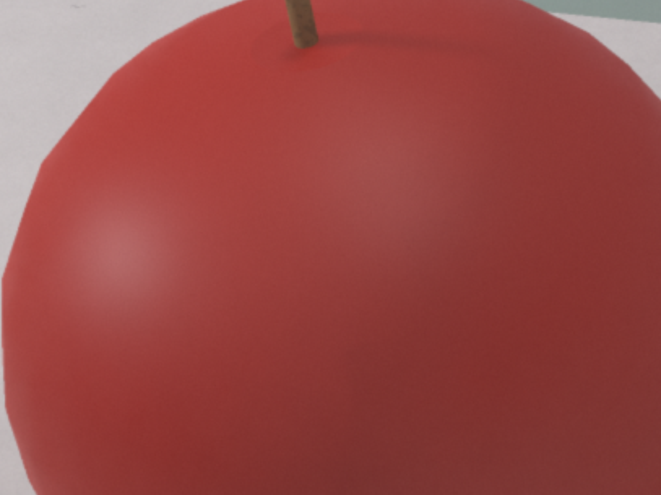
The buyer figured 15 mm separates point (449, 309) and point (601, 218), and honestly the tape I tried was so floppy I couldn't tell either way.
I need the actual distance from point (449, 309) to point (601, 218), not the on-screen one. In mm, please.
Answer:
19 mm
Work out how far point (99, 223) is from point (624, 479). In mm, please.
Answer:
57 mm
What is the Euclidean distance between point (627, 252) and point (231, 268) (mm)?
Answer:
38 mm
